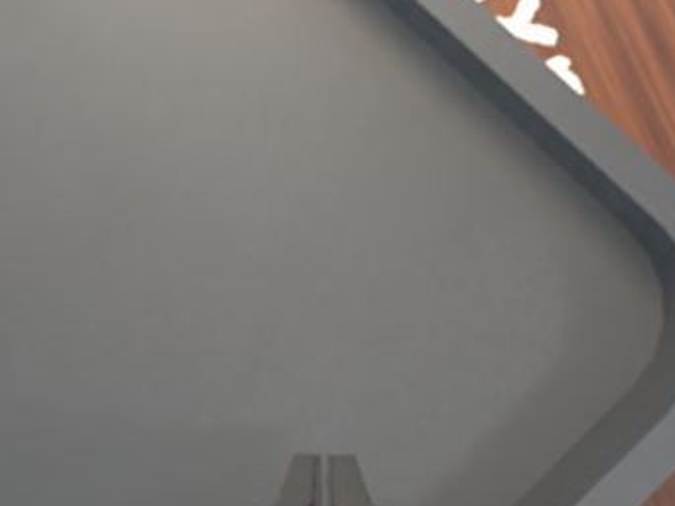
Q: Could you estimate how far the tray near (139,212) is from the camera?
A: 6.5 inches
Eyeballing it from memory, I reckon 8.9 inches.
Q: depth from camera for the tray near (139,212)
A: 6.5 inches
